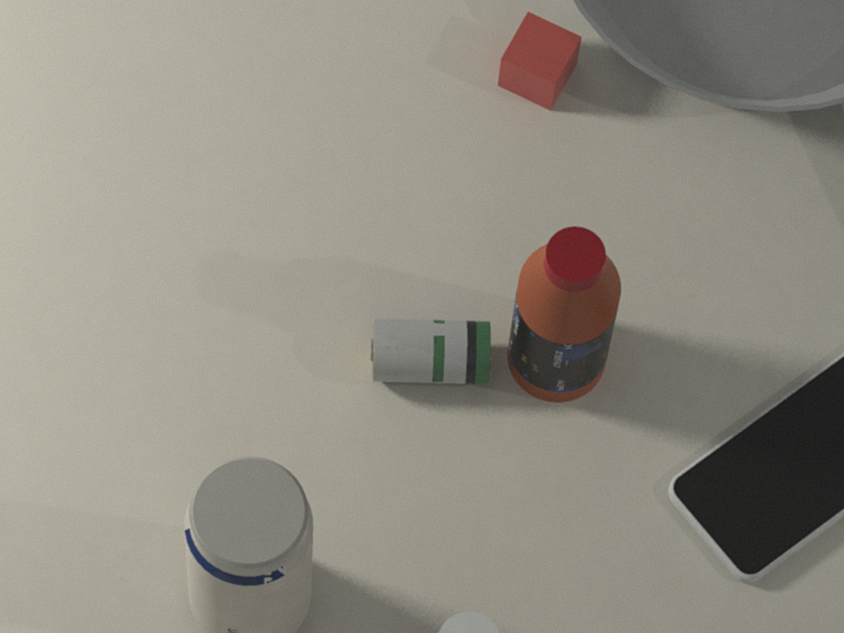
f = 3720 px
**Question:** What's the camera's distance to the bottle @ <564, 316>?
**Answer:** About 1.86 m from the camera.

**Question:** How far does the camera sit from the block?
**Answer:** It's roughly 1.99 m from the lens.

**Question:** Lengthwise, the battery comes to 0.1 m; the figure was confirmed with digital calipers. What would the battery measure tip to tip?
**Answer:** 0.1 m, going by the figure you gave.

